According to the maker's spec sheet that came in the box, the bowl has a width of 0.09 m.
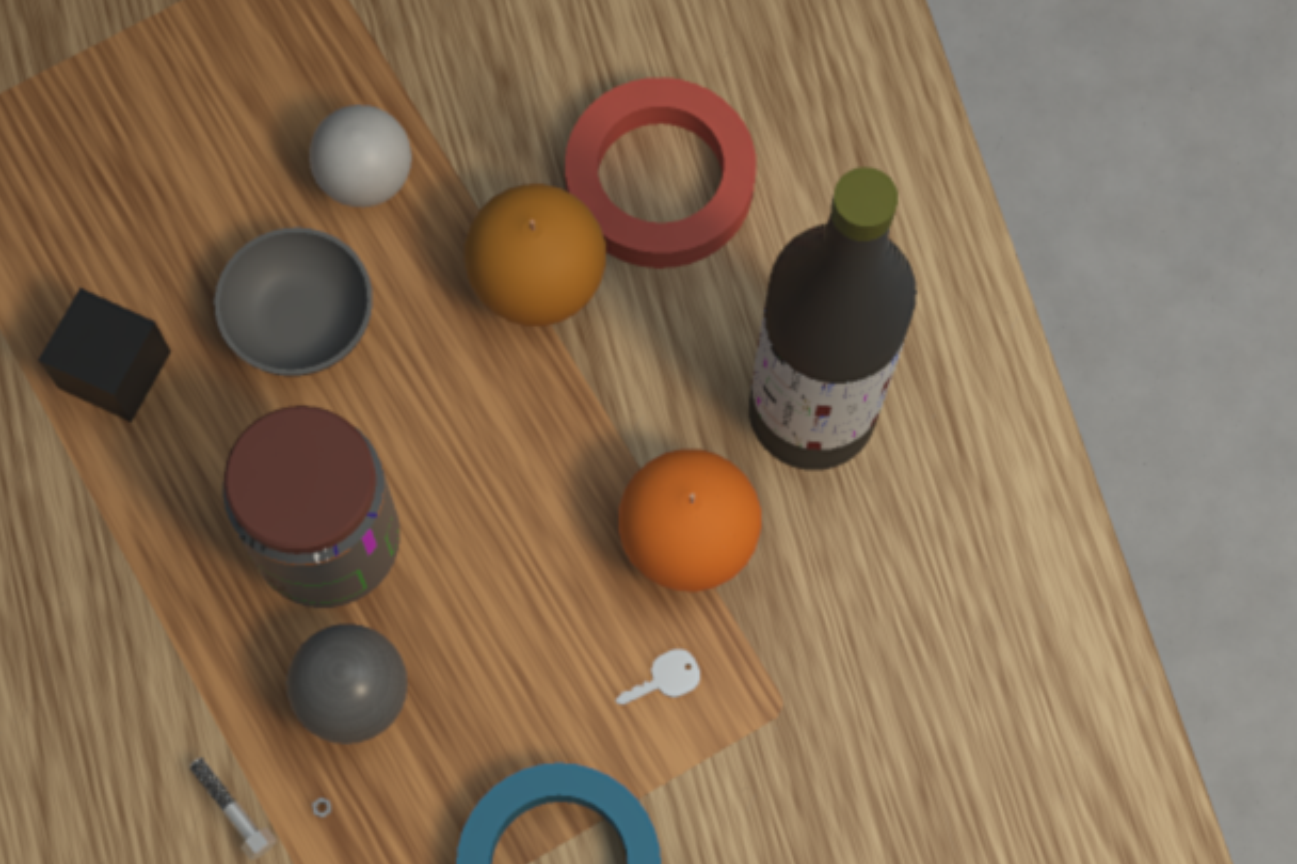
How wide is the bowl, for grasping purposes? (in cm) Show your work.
True span = 9.0 cm (given)
Answer: 9.0 cm
